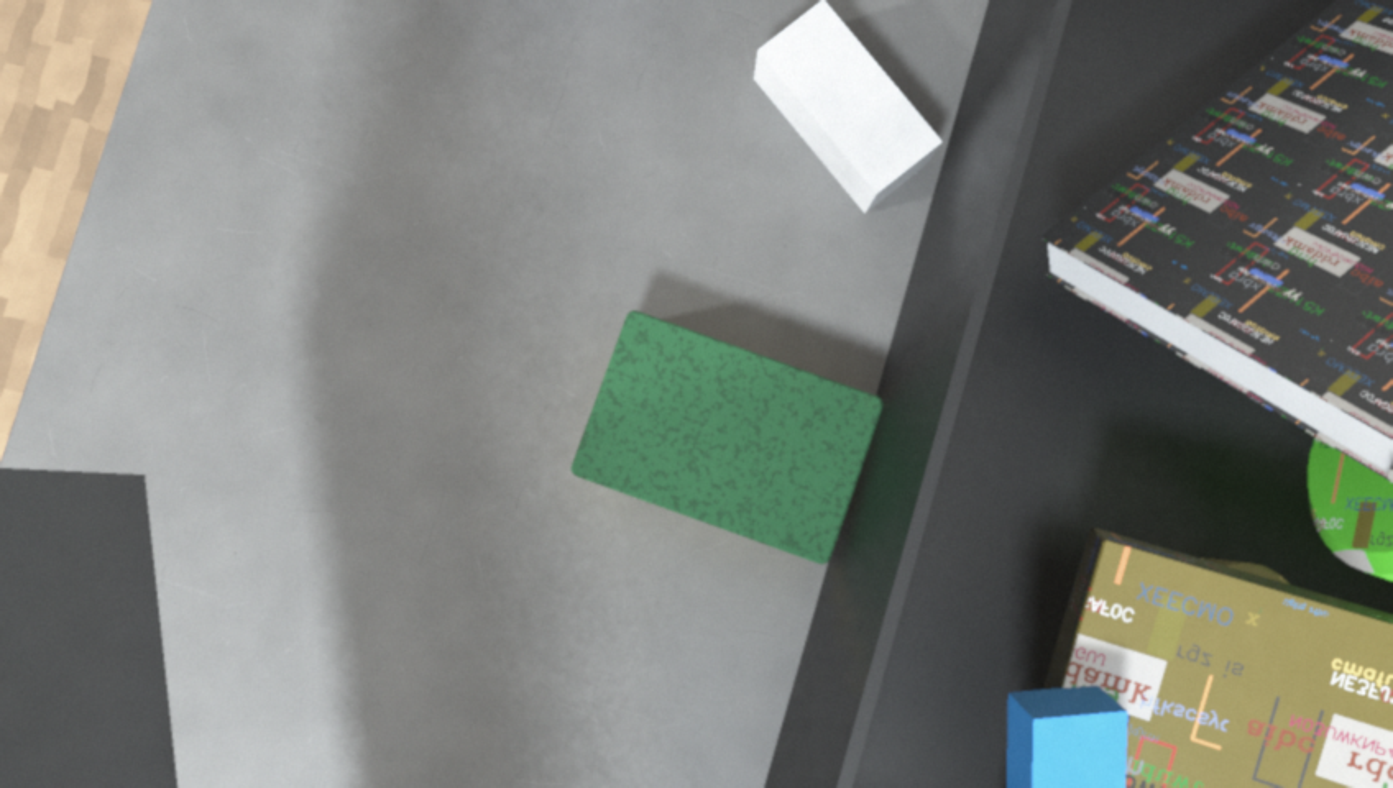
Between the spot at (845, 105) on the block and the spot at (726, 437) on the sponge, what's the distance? Taking depth into account, the spot at (845, 105) on the block and the spot at (726, 437) on the sponge are 15 cm apart.
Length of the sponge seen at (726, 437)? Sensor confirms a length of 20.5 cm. The true length of the sponge seen at (726, 437), not its pixel size, is 20.5 cm.
